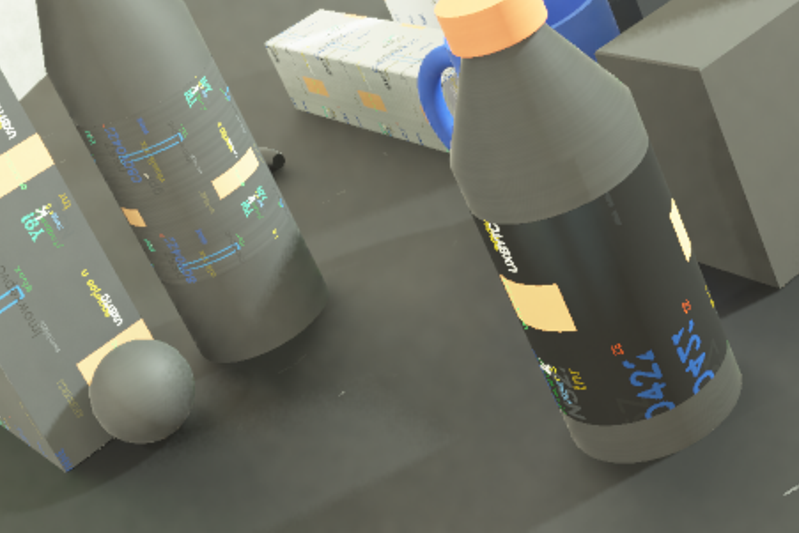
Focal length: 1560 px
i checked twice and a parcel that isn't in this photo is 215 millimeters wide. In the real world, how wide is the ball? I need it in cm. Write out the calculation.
Distance from the camera ~ 59.0 cm
Edges: (91, 391), (193, 391)
Size in pixels = 193 - 91 = 102 px
Physical size = distance from the camera * size in pixels / focal length = 59.0 * 102 / 1560 = 3.9 cm
